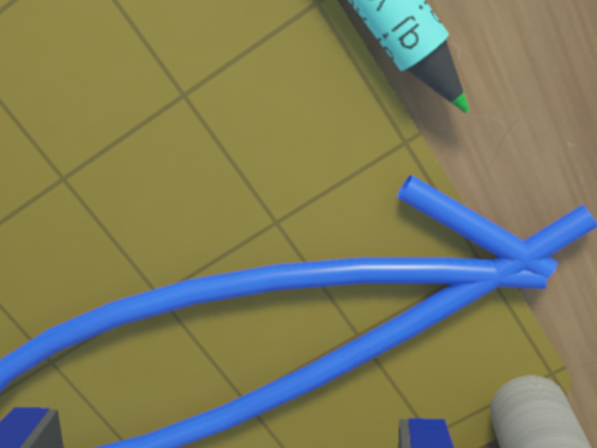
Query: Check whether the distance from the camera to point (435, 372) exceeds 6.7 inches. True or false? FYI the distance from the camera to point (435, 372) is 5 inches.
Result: false
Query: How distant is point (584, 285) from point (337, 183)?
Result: approximately 2.1 inches
